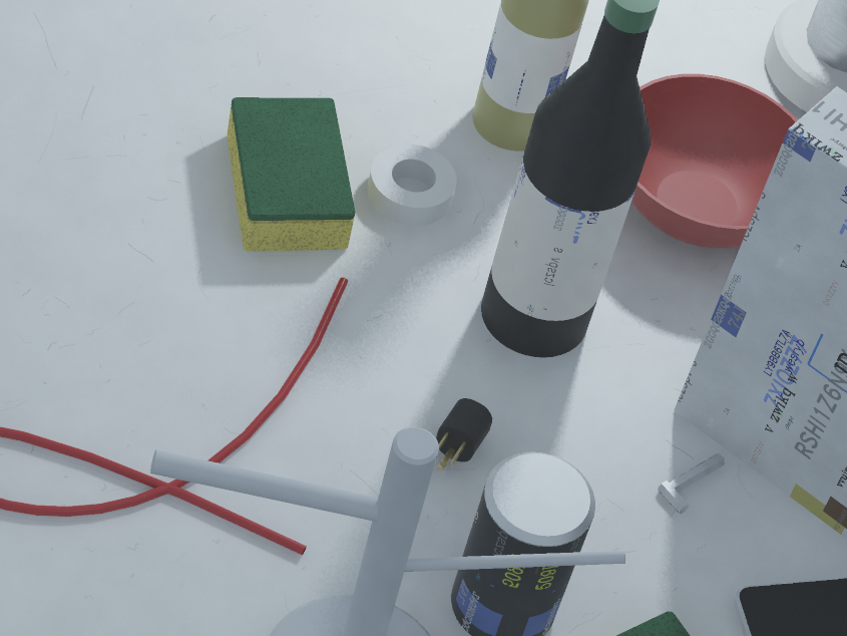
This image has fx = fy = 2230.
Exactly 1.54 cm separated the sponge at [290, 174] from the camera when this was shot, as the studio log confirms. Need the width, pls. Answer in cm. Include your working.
1.54 cm can't be right, so I'll go by the picture.
Depth ≈ 153.8 cm
Edges: (233, 181), (346, 165)
Size in pixels = √((346 − 233)² + (181 − 165)²) = 114 px
Actual size = depth × size in pixels / focal length = 153.8 × 114 / 2230 = 7.9 cm
